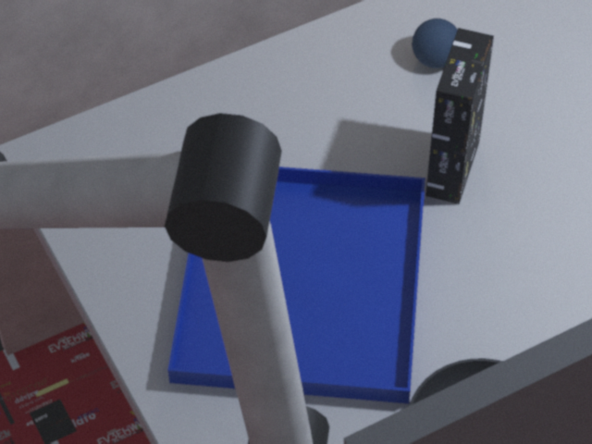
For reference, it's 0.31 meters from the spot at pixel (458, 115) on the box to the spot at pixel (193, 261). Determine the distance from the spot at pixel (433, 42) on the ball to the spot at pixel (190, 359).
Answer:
About 0.461 meters.
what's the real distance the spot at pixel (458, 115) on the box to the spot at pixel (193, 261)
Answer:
0.31 meters.
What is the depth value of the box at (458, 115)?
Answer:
About 1.576 meters.
